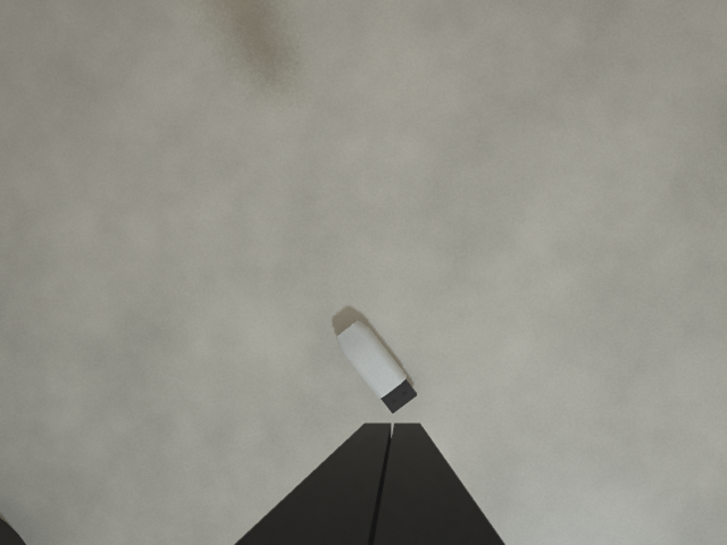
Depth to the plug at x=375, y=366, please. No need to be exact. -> about 23 cm
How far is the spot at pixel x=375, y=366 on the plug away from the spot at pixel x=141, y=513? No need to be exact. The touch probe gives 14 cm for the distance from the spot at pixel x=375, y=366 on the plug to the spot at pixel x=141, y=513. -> 14 cm
